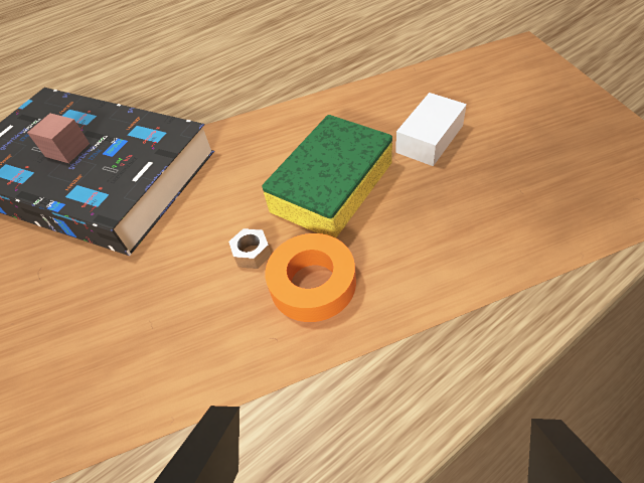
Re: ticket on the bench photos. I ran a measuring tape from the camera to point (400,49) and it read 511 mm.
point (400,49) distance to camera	511 mm
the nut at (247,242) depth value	360 mm
